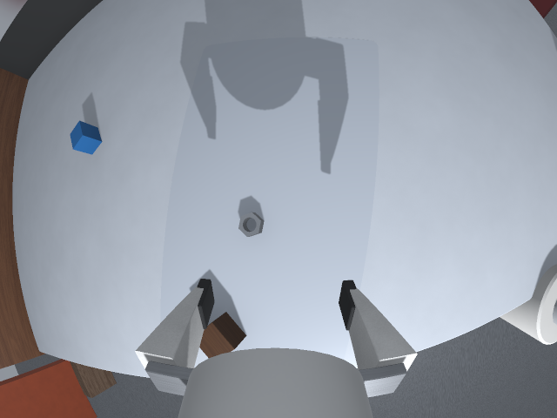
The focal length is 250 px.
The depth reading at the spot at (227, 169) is 23.8 centimetres.
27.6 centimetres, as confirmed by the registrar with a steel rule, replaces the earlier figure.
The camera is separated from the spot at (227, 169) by 27.6 centimetres.
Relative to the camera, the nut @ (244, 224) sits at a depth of 26.2 centimetres.
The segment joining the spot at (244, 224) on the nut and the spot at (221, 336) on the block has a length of 12 centimetres.
